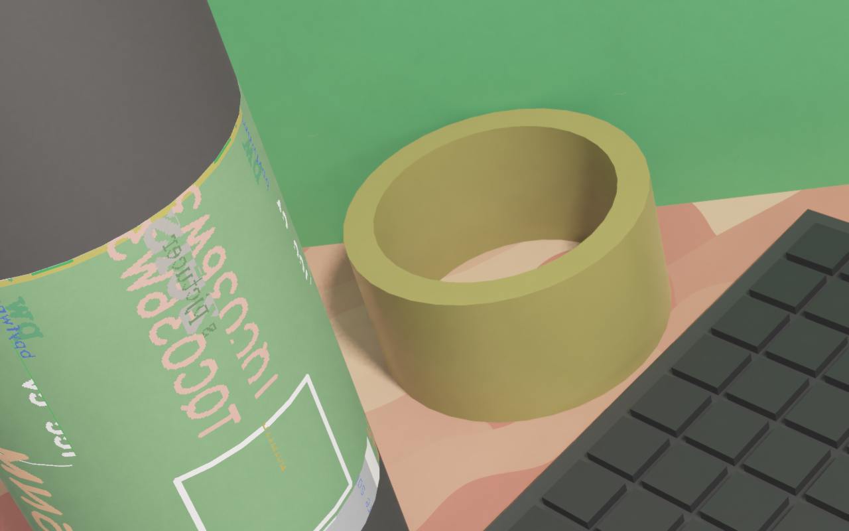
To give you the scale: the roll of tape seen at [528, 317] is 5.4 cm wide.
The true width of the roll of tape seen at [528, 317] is 5.4 cm.
